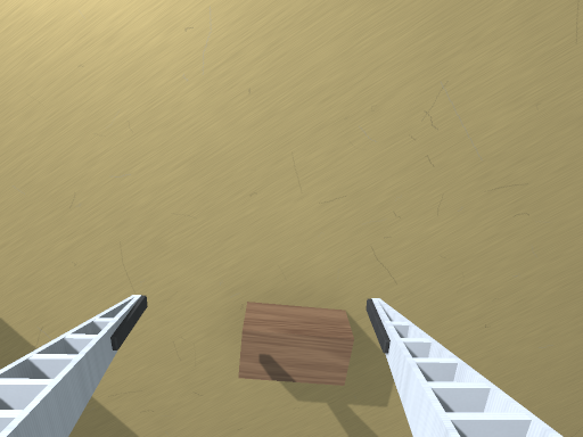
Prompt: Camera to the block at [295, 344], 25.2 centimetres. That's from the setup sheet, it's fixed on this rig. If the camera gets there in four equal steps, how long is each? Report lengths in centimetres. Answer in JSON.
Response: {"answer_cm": 6.3}

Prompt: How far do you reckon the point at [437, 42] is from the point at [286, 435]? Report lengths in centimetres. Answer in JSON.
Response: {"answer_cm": 36.8}

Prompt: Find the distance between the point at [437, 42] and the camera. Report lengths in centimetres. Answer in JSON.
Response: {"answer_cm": 22.2}

